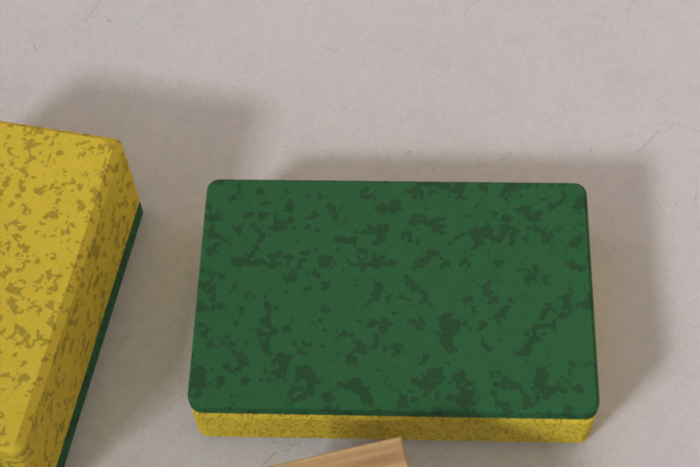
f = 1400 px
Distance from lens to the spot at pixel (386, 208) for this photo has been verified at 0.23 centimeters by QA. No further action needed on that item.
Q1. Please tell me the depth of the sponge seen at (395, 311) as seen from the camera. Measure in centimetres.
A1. 38.2 centimeters

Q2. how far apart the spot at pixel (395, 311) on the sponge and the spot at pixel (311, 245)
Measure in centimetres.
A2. 3.1 centimeters

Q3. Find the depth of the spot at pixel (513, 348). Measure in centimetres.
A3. 37.6 centimeters

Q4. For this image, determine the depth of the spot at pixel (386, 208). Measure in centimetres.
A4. I think there's been a mix-up: it looks like 39.8 centimeters, not 0.23 centimeters.

